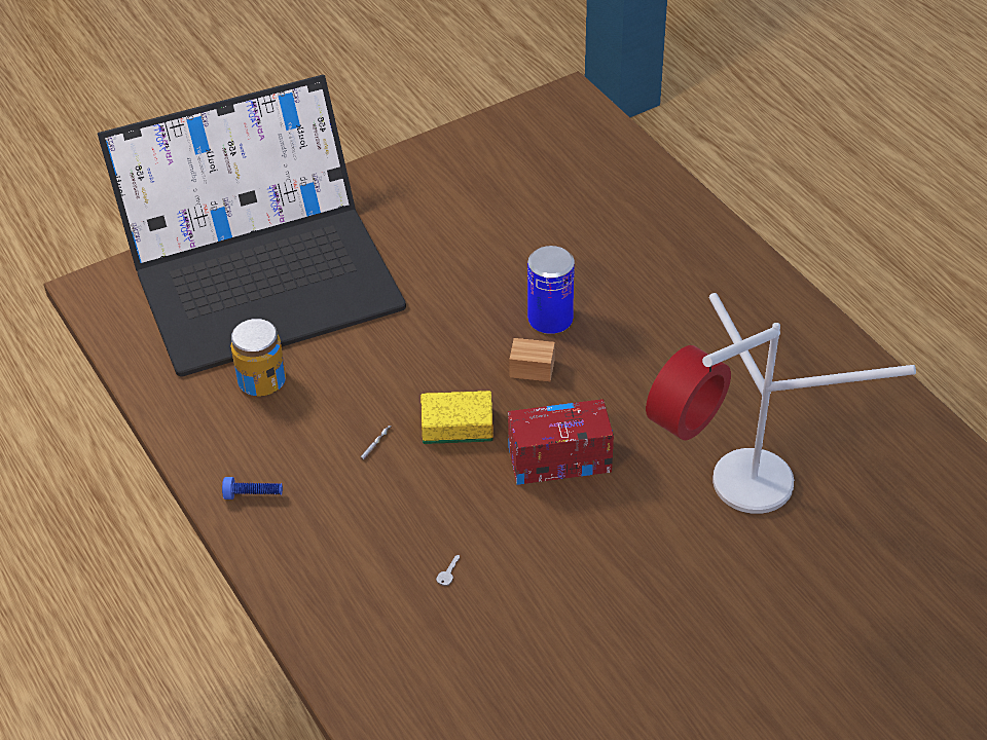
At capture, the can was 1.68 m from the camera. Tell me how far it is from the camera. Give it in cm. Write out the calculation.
Distance: about 168.0 cm (as stated)
Answer: 168.0 cm
